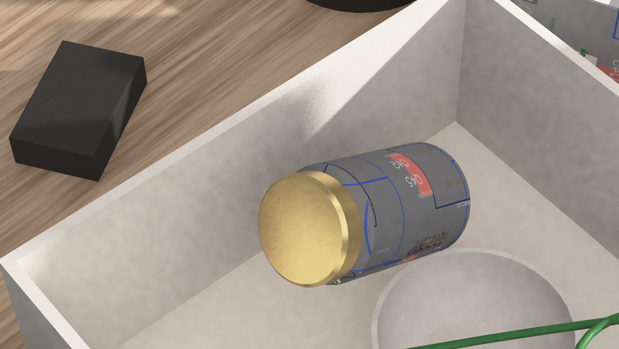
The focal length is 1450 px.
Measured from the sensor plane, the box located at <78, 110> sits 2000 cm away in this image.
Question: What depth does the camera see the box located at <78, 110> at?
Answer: About 85.6 cm, going by the photo. Is 2000 cm a typo?

